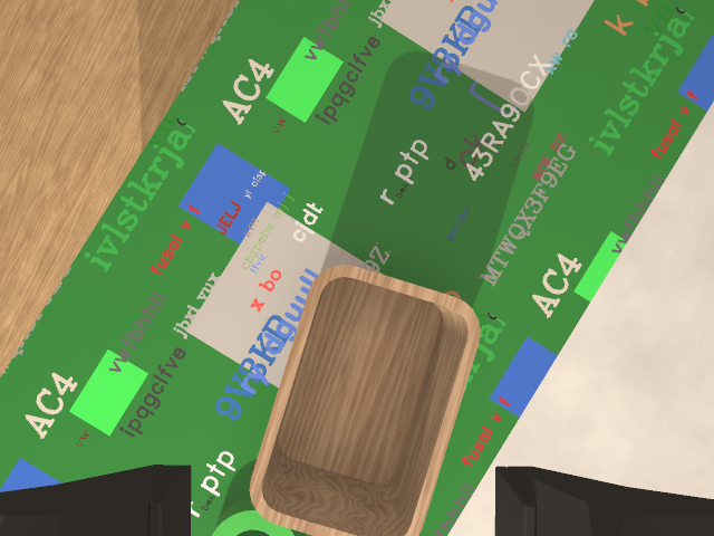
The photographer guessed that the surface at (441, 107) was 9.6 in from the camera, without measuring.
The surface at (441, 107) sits 14.1 in from the camera.
